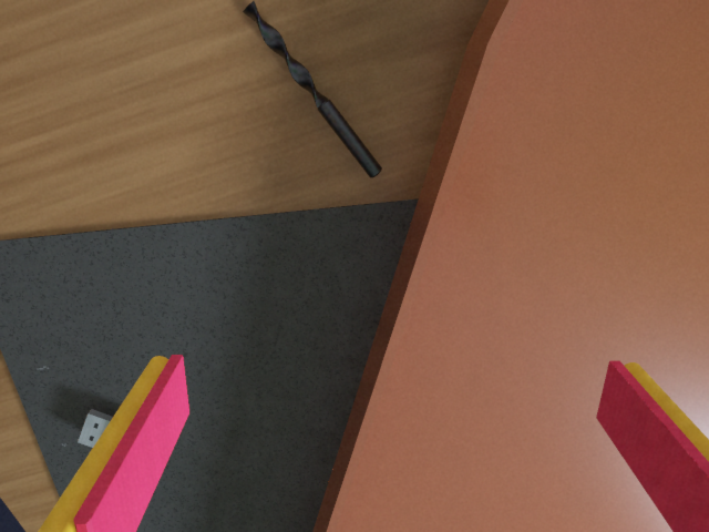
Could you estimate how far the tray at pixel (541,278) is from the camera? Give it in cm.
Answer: 17.3
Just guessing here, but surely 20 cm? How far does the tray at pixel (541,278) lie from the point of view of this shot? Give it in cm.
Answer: 17.3
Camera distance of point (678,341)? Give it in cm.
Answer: 18.3
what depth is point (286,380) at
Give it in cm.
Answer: 18.9
